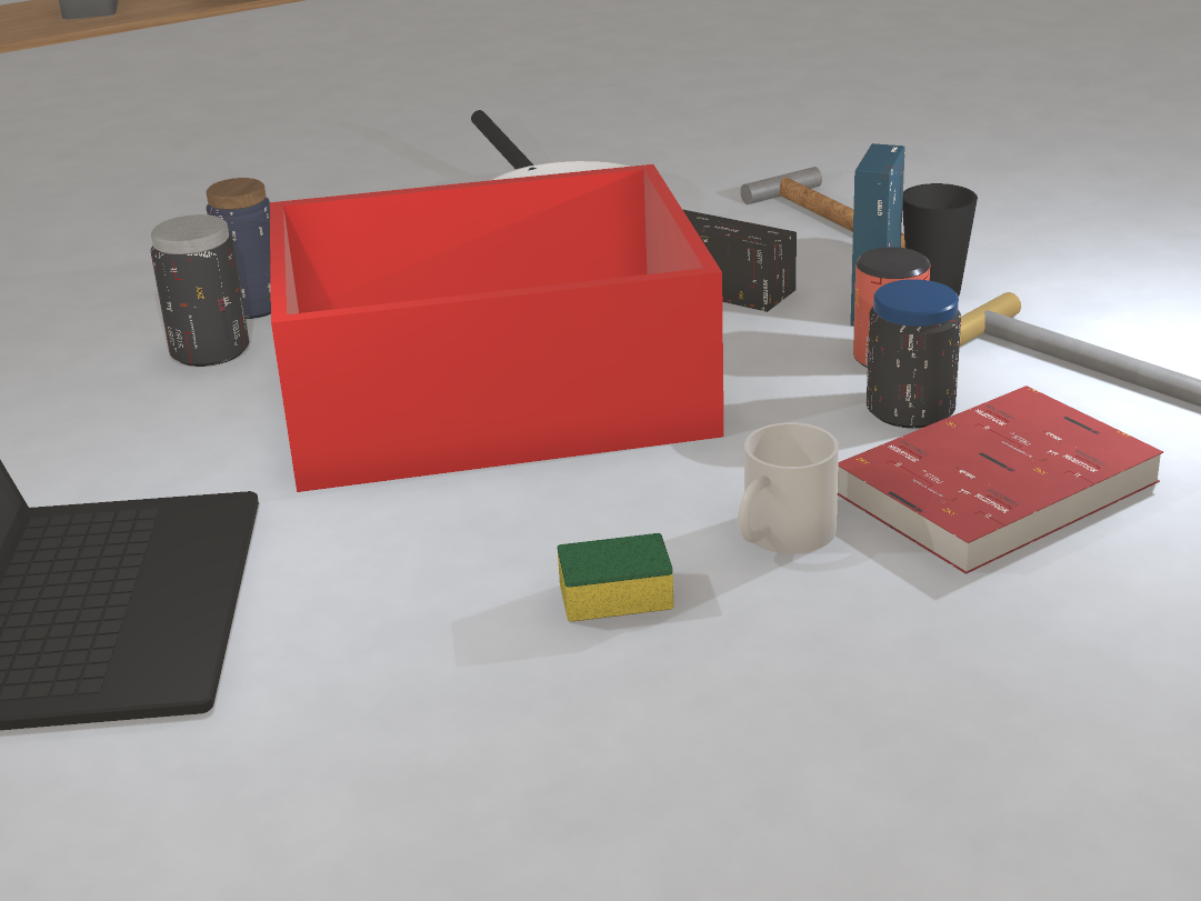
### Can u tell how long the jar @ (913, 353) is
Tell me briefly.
0.14 meters, roughly.

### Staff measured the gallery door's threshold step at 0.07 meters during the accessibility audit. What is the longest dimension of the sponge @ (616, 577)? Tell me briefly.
It measures roughly 0.09 meters.

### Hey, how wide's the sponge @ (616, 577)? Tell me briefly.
Maybe 0.06 meters.

